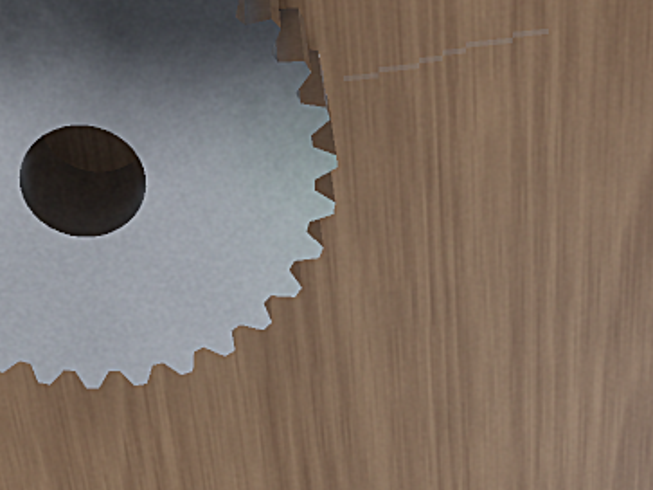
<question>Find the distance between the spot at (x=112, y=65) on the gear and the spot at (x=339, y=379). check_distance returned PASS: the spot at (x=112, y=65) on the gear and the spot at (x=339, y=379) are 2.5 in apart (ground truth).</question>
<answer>The stated value is 2.5 in.</answer>
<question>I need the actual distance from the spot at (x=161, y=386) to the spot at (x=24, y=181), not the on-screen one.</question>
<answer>I get 1.8 in.</answer>
